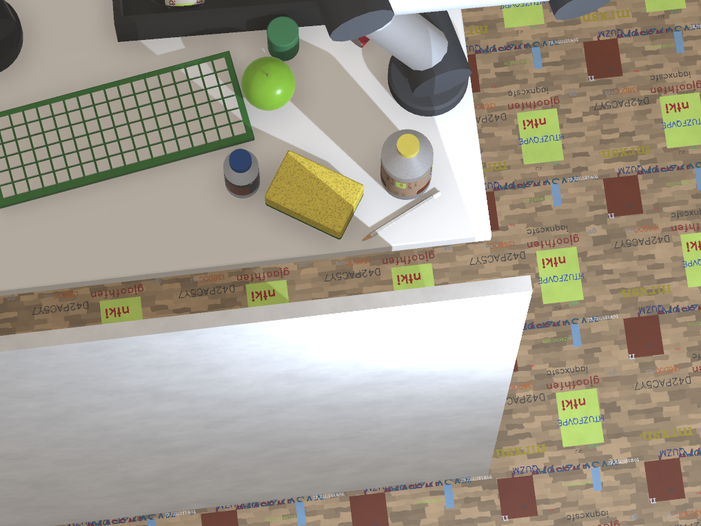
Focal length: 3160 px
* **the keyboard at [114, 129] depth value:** 4.3 metres.
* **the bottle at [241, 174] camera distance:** 4.2 metres.
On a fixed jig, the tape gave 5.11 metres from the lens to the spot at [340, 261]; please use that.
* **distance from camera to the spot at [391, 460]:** 4.81 metres.
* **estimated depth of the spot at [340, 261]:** 5.11 metres.
